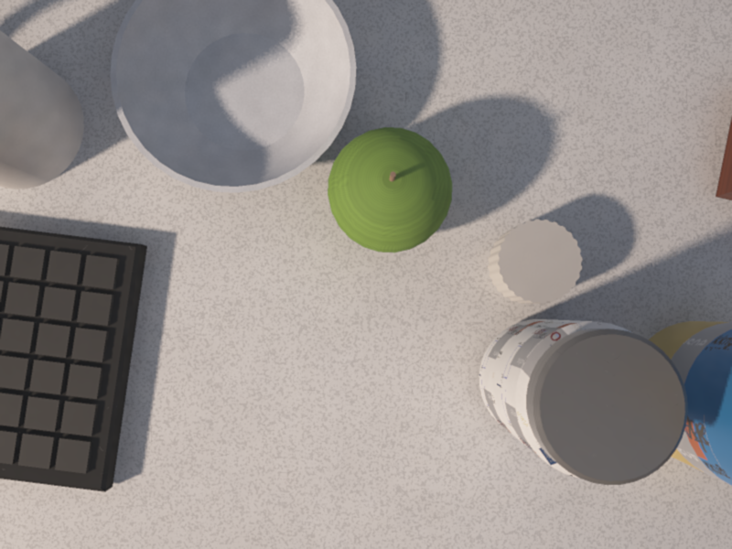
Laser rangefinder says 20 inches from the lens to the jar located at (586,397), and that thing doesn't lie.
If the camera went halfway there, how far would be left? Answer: 10 inches
